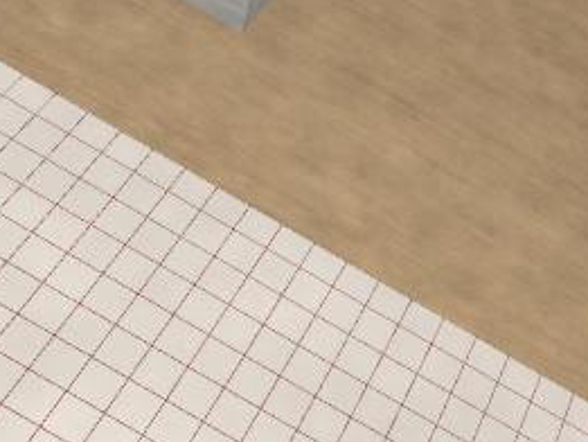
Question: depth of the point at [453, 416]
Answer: 14.3 inches.

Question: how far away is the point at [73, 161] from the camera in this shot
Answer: 15.3 inches.

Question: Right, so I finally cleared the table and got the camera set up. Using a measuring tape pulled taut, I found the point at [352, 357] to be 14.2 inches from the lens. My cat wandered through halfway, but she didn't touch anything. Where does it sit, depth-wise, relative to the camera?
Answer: 14.2 inches.

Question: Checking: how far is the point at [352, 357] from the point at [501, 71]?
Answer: 45.5 inches.

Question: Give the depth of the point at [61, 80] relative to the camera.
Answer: 48.2 inches.

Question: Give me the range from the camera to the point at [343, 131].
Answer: 50.8 inches.

